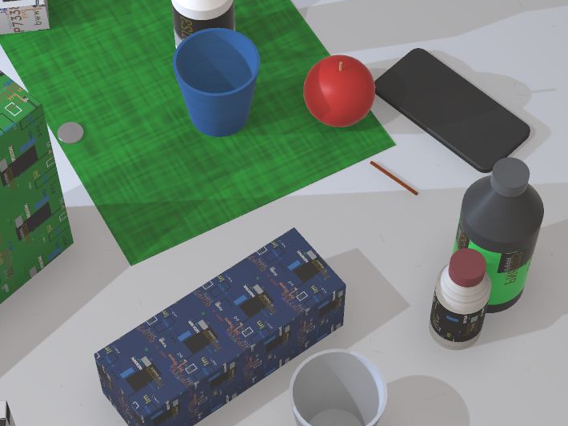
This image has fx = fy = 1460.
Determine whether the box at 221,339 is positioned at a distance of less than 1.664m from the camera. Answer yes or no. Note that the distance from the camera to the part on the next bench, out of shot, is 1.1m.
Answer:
yes
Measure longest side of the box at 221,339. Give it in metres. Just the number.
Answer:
0.213
